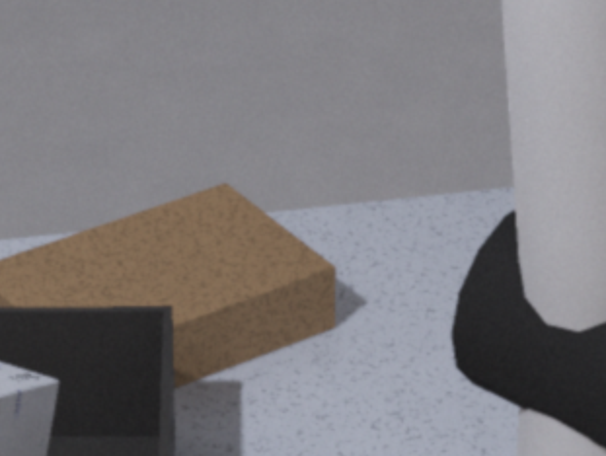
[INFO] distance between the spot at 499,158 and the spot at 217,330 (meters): 1.7
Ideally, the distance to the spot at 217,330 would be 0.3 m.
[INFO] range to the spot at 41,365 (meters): 1.3
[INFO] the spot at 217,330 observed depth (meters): 1.3
